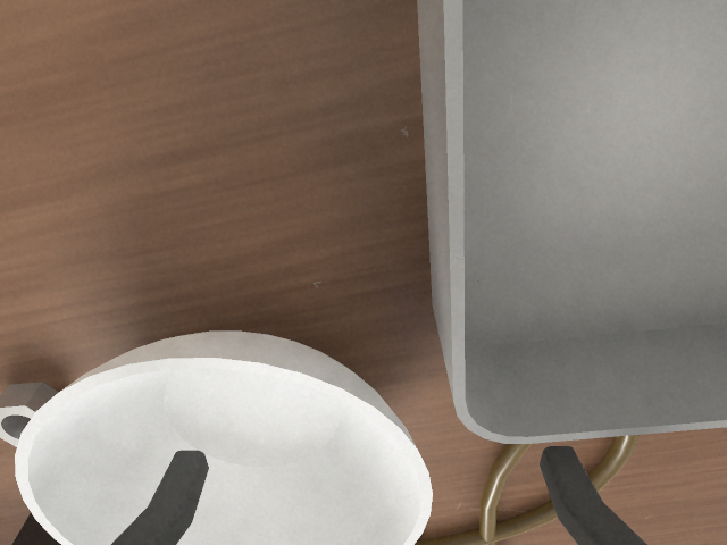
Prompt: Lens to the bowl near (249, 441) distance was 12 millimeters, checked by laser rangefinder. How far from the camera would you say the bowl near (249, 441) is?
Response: Roughly 166 millimeters. The 12 millimeters figure must have the wrong number or unit.

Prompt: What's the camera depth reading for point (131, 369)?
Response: 103 millimeters

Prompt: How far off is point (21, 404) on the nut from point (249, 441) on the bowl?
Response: 69 millimeters

